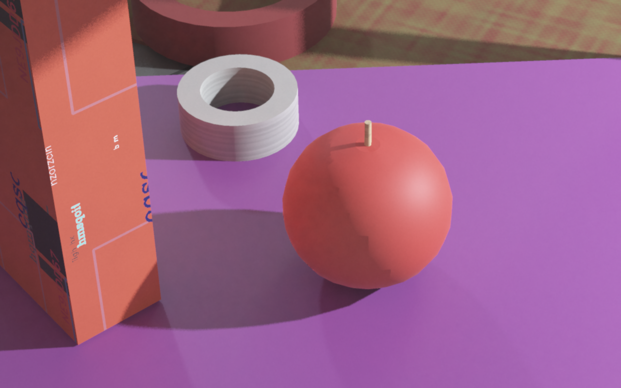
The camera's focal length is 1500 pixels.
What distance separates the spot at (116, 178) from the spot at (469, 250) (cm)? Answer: 15 centimeters
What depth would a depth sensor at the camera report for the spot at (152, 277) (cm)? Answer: 56.2 centimeters
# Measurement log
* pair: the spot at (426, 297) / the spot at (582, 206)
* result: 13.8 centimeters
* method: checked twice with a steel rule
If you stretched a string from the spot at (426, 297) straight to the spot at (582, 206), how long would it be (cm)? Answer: 13.8 centimeters
